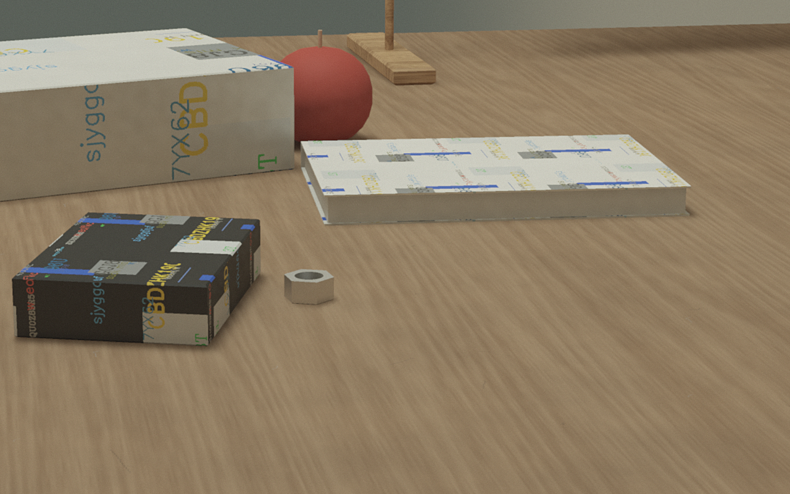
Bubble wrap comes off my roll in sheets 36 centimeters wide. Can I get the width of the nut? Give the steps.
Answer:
Distance ≈ 85.2 cm
Endpoints: (284, 287), (333, 287)
Apparent size = 333 - 284 = 49 px
Focal length ≈ 1960 px
Real size = distance × apparent size / focal length = 85.2 × 49 / 1960 = 2.1 cm
